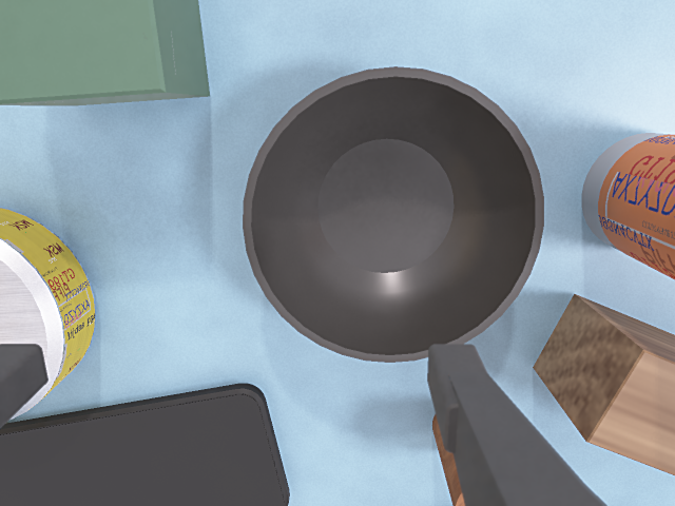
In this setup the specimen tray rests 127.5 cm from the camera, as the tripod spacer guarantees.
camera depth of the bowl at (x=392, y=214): 21.4 cm.
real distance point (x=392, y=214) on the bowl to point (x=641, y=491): 18.1 cm.
